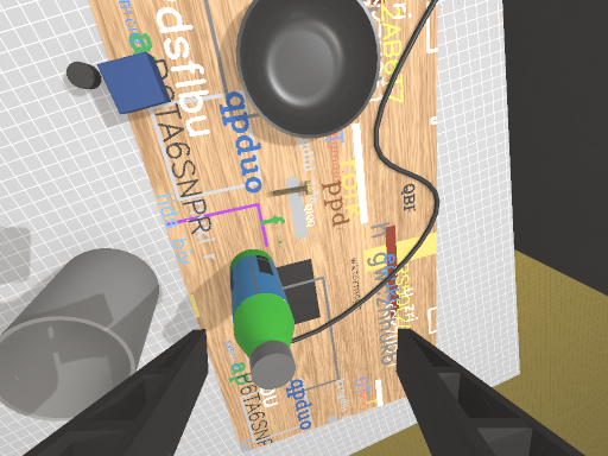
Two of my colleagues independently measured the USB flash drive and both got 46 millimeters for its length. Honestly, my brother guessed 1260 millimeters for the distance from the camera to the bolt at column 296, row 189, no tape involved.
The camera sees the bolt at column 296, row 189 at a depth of 327 millimeters.
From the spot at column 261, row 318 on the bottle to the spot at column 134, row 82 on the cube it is 196 millimeters.
